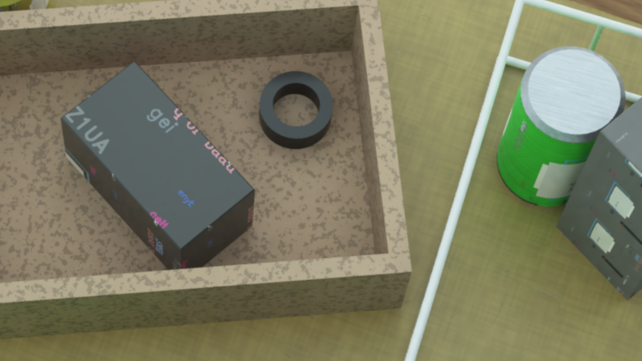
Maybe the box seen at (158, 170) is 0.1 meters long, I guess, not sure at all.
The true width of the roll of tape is 0.05 meters.
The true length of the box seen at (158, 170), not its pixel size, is 0.13 meters.
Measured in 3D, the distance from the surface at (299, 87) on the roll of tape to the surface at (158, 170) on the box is 0.14 meters.
